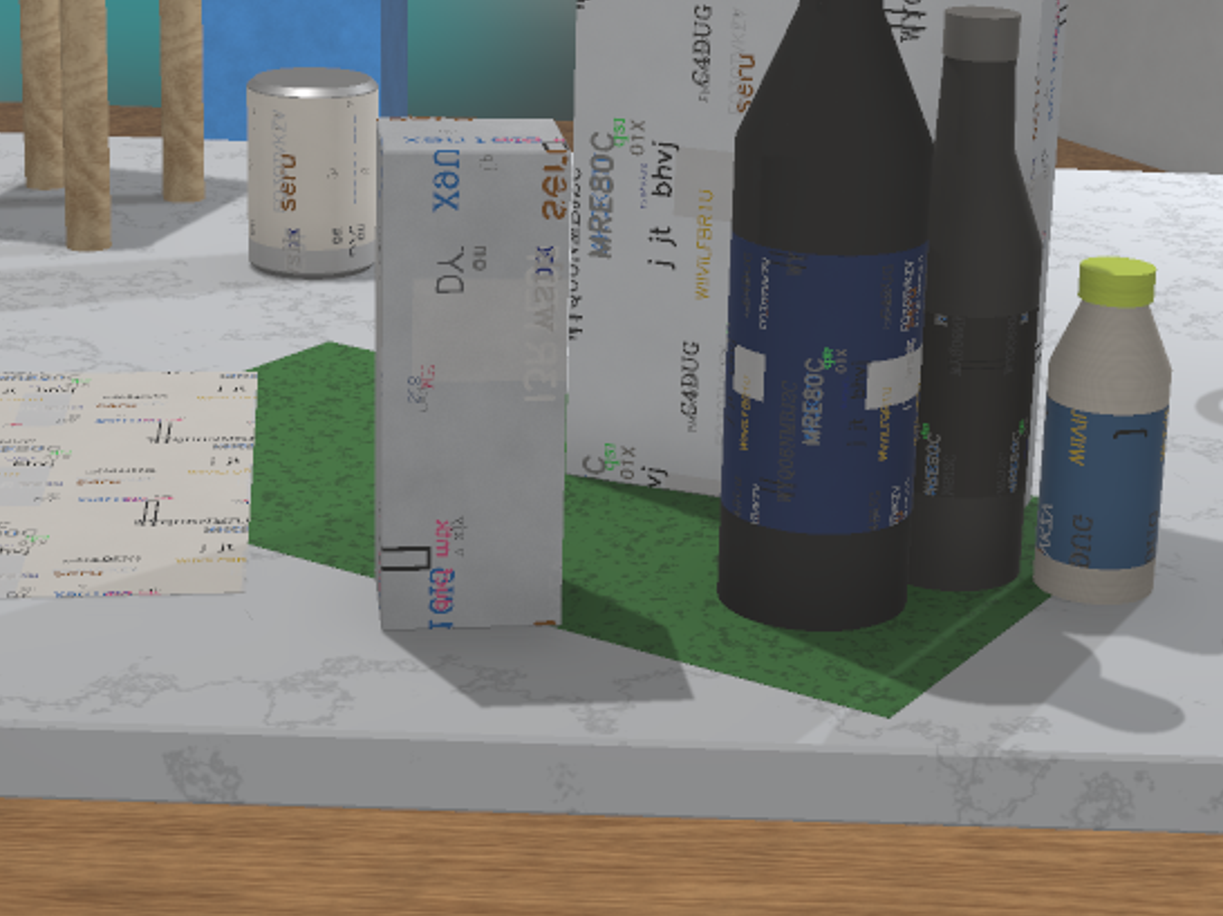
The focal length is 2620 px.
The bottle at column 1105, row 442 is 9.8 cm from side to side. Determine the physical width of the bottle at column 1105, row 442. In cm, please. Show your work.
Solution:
Real size = 9.8 cm (given)
There's nothing to calculate: the width is 9.8 cm.
